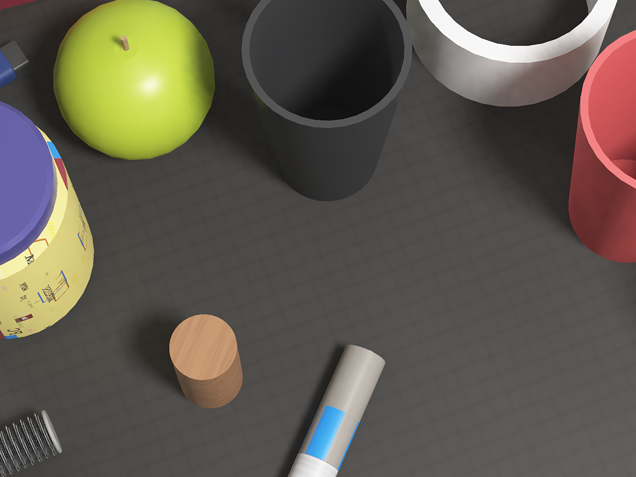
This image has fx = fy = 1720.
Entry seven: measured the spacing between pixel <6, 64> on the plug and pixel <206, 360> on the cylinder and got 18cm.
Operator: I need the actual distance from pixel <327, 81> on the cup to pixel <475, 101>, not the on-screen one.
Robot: Approximately 7.2cm.
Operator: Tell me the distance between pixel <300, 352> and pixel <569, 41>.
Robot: Approximately 17.5cm.
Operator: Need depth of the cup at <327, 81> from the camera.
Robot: Approximately 74.7cm.
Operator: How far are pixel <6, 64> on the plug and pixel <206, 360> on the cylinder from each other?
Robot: 18cm.
